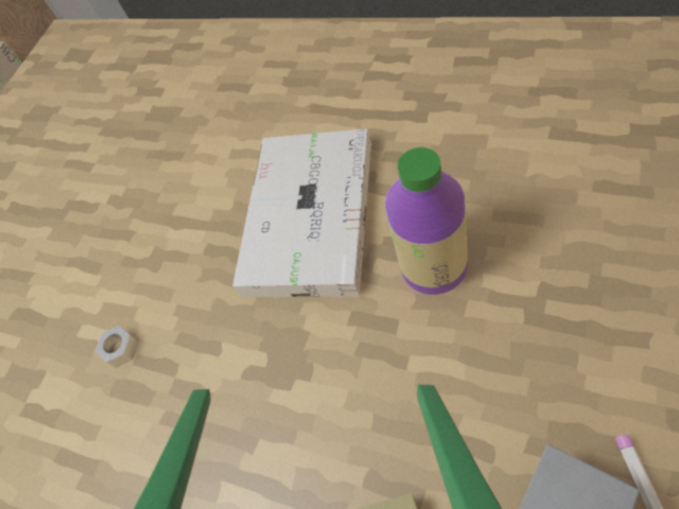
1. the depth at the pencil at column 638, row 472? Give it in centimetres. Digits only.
39.4
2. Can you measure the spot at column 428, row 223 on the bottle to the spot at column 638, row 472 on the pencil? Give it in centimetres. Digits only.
22.2
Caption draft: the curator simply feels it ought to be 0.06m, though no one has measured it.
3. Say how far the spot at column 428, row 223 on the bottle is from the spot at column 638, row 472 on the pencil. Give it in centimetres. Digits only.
22.2
